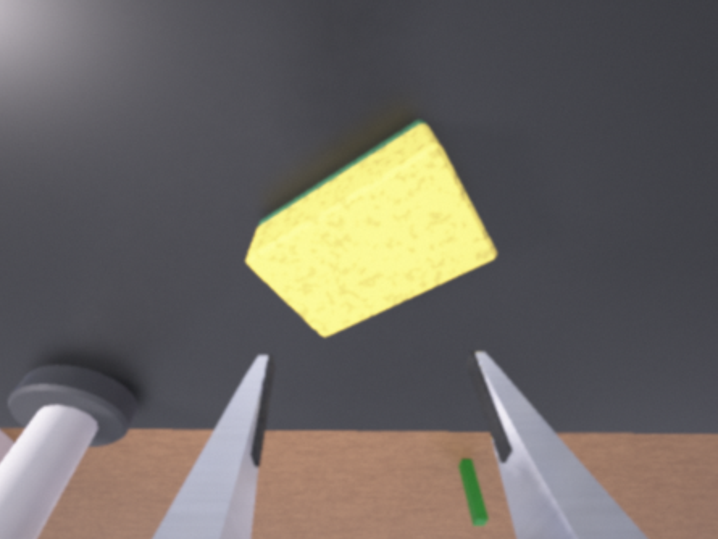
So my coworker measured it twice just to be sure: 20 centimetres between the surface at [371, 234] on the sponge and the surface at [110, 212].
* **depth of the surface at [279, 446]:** 290.8 centimetres
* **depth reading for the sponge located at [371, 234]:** 22.1 centimetres
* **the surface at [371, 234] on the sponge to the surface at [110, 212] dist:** 20 centimetres
